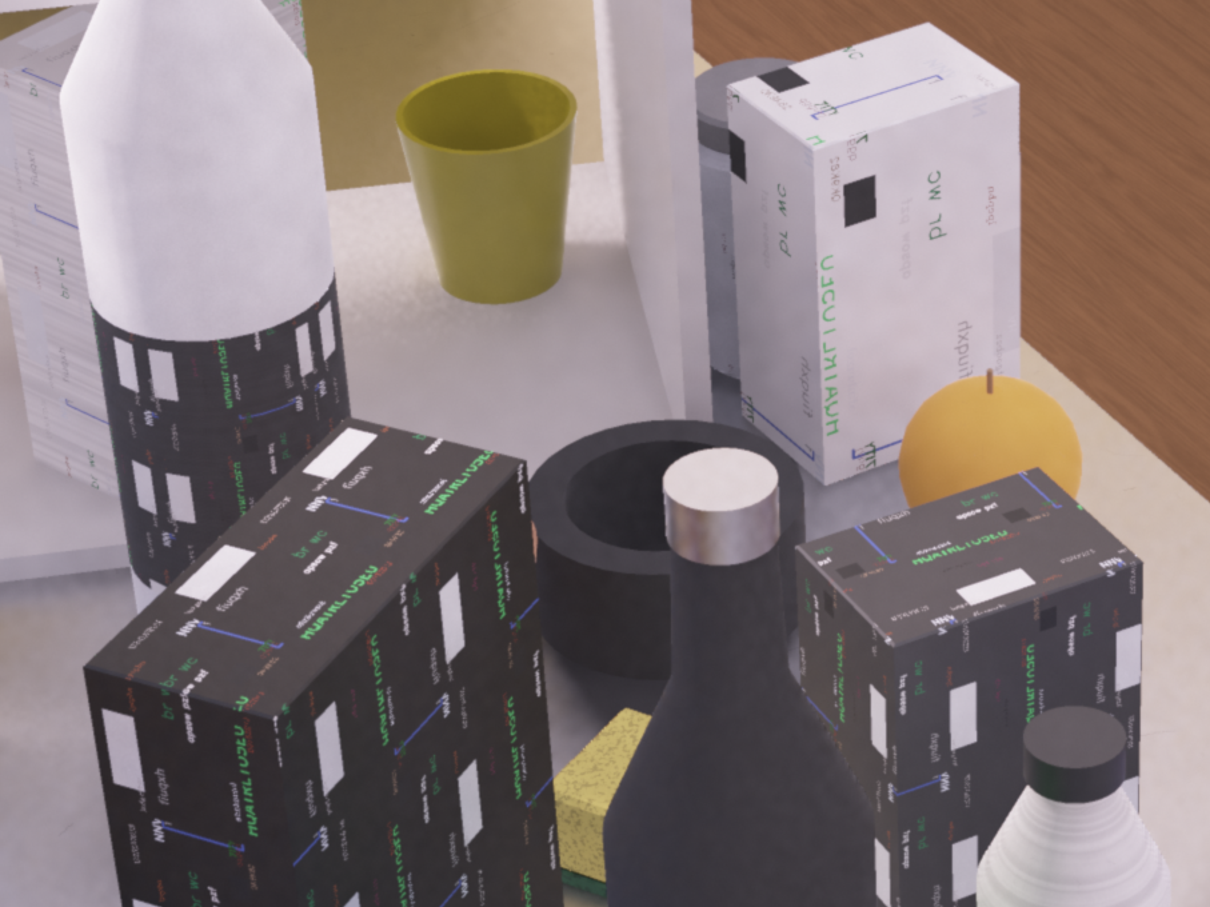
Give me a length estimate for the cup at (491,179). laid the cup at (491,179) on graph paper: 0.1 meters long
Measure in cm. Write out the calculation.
Actual size ≈ 10.0 cm (given)
There's nothing to calculate: the length is 10.0 cm.
